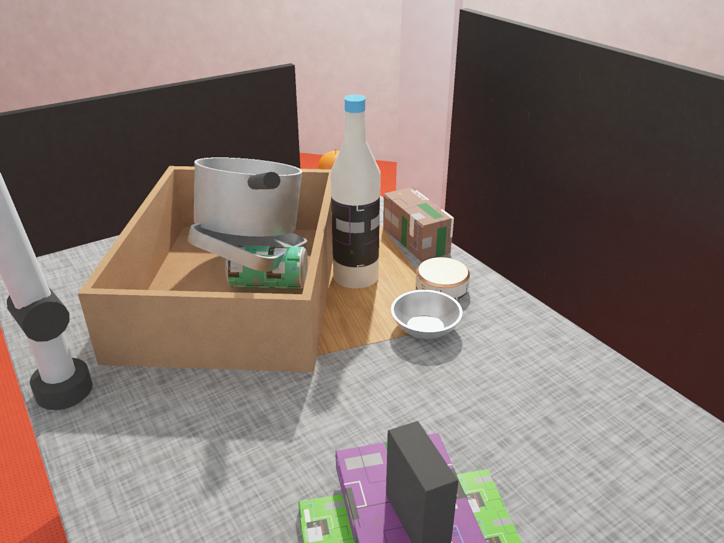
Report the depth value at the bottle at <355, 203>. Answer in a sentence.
It's 99.1 cm away.

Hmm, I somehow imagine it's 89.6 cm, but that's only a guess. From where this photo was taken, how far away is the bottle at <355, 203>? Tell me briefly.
Roughly 99.1 cm.

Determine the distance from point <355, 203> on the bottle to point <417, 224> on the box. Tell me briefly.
16.7 cm

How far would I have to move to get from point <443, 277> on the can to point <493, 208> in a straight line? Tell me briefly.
Roughly 54 cm in a straight line.

